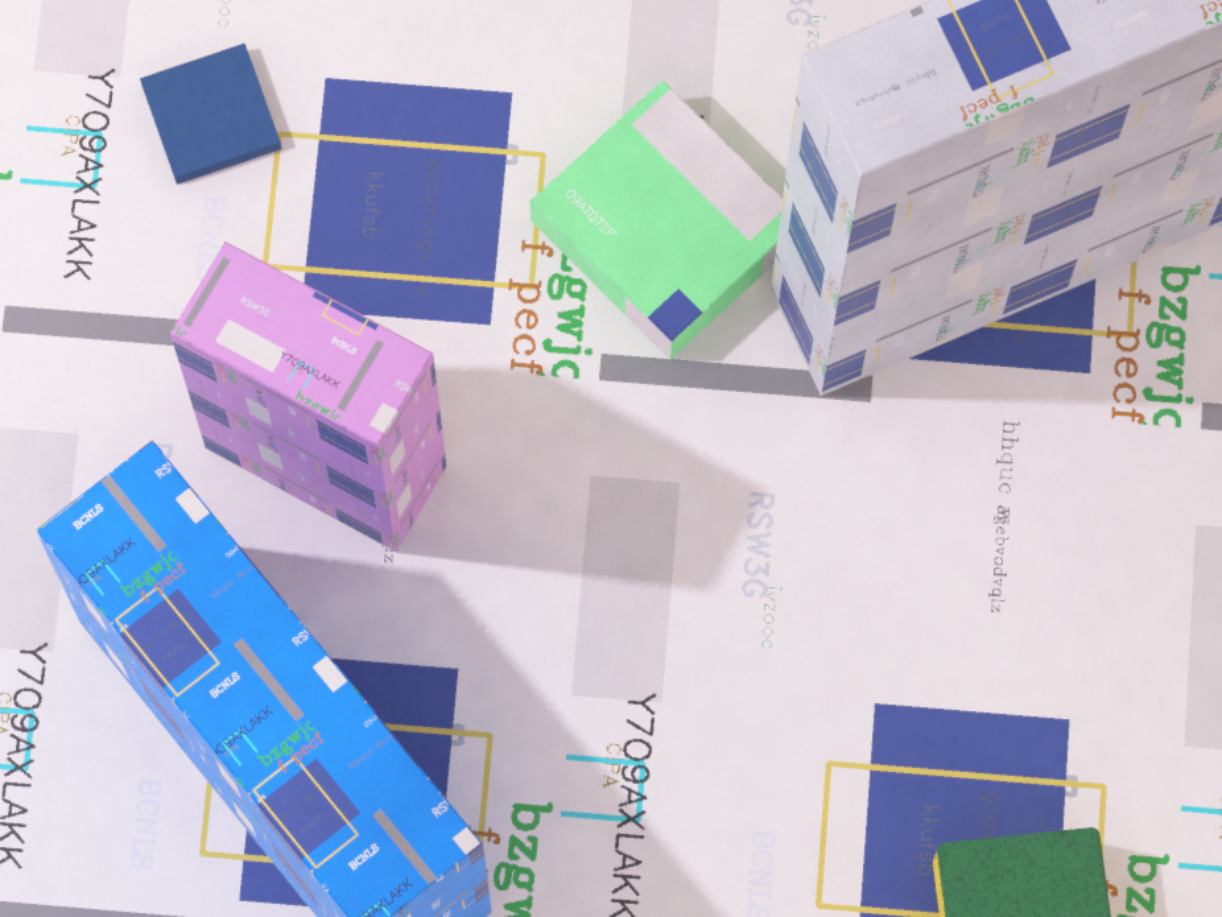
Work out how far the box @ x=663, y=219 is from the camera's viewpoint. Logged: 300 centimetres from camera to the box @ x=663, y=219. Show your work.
Distance = 300.0 cm (from the question)
There's nothing to calculate: the depth is 300.0 cm.
